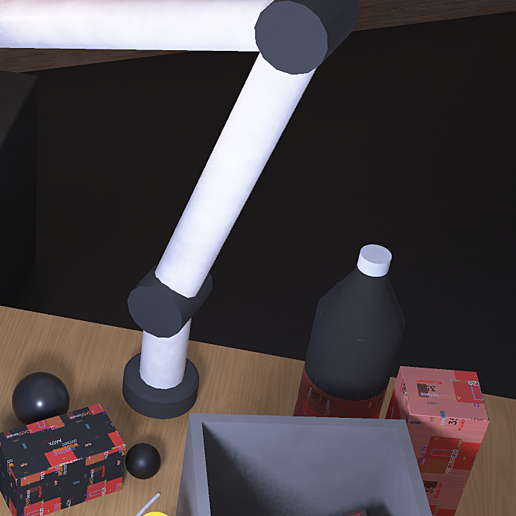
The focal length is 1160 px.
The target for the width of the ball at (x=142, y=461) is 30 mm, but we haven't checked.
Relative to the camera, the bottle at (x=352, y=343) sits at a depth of 1136 mm.
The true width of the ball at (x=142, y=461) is 38 mm.
